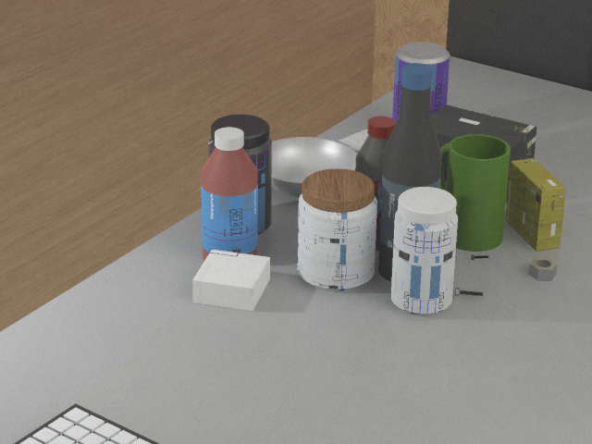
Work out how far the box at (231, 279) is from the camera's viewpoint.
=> It's 156 centimetres away.
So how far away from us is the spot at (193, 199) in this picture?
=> It's about 344 centimetres away.
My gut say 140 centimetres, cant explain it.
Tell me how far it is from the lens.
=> The depth is 344 centimetres.
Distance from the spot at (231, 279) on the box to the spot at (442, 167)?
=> About 30 centimetres apart.
